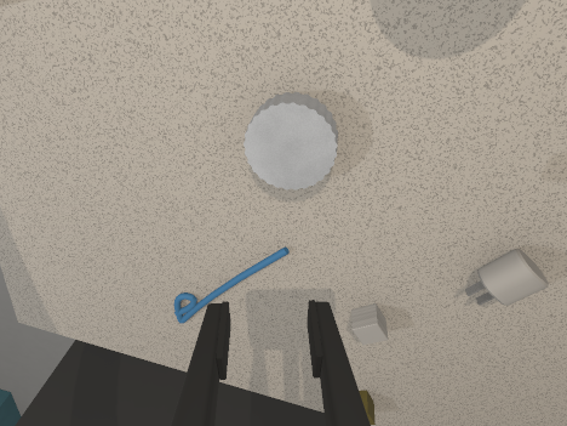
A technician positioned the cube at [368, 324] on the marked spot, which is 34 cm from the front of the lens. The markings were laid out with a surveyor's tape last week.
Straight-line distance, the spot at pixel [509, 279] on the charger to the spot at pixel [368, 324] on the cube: 12 cm.
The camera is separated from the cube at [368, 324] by 34 cm.
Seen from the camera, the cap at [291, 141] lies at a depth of 25 cm.
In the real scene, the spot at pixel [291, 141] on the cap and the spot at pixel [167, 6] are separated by 12 cm, point to point.
